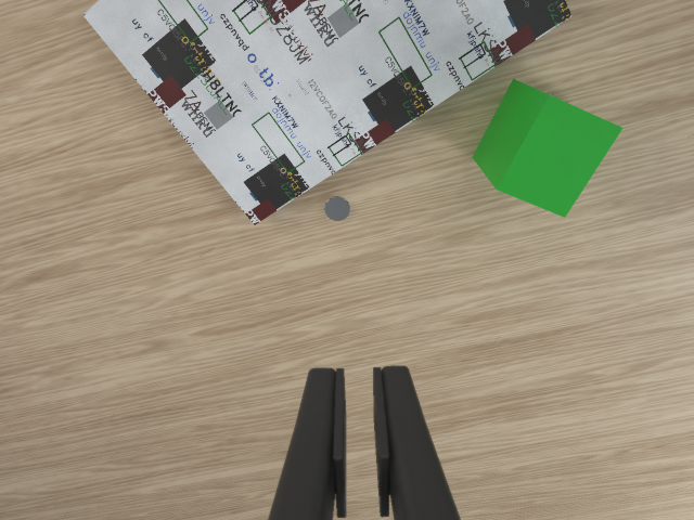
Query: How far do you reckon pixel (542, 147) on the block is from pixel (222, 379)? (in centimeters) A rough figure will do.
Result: 34 centimeters
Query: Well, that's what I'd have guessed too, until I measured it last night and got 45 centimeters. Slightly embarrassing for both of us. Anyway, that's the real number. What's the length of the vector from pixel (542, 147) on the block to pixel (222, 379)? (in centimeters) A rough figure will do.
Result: 45 centimeters
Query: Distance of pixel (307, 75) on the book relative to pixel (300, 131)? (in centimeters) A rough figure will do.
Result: 5 centimeters
